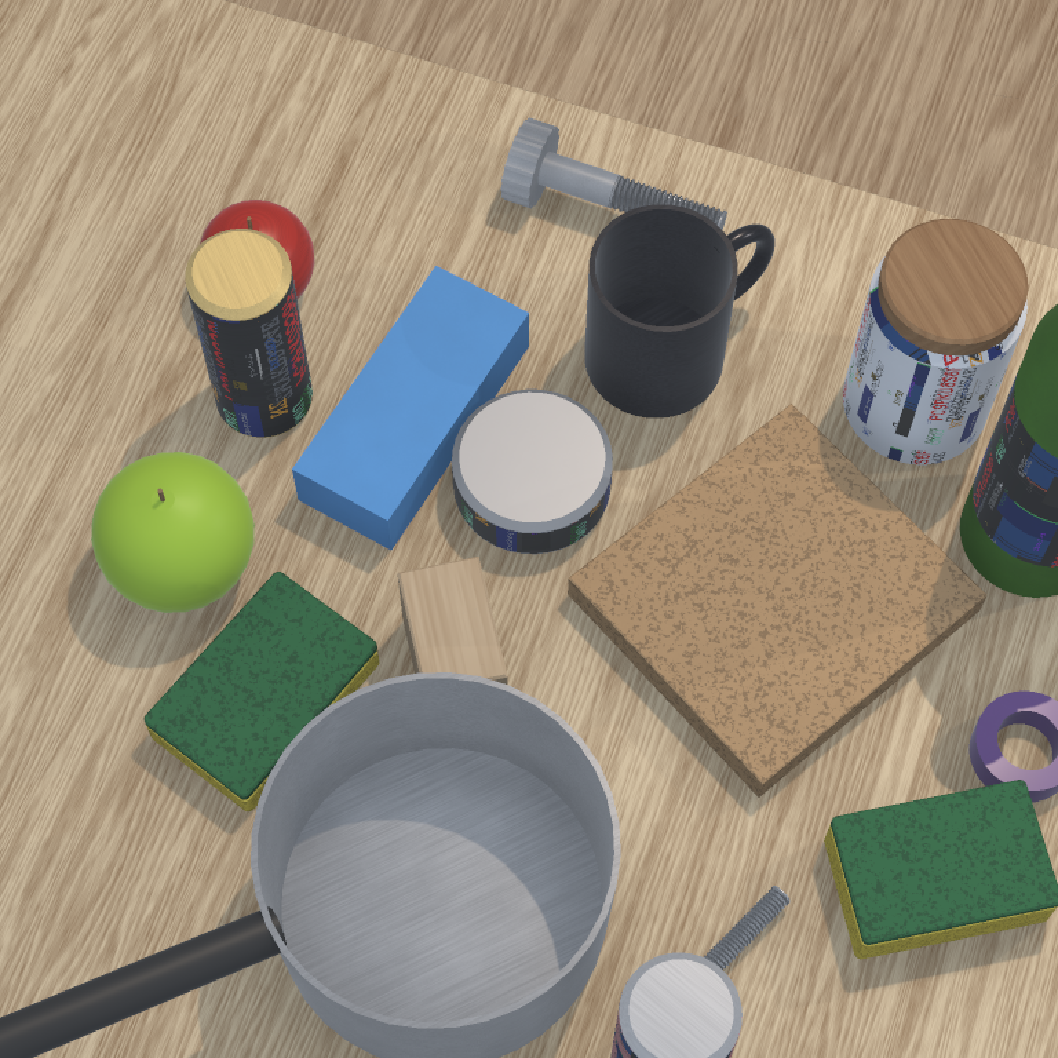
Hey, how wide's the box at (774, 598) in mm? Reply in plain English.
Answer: My estimate is 162 mm.
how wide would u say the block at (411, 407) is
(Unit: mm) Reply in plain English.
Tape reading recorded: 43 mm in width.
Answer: 43 mm wide.
